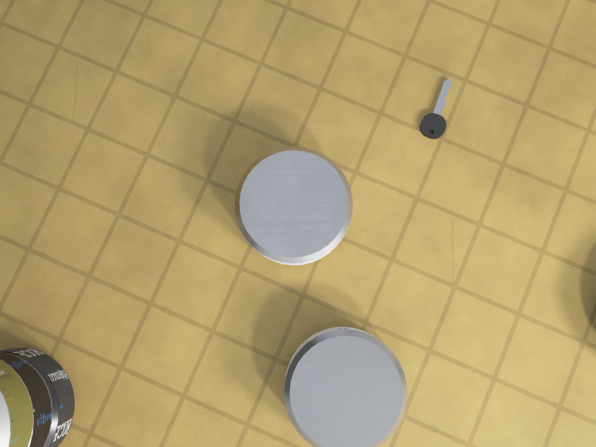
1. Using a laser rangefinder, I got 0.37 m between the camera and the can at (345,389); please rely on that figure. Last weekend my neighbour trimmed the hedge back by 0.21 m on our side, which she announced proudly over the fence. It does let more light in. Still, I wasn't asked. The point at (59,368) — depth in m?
0.4 m.
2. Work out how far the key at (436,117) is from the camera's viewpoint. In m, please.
0.42 m.
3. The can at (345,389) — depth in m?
0.37 m.
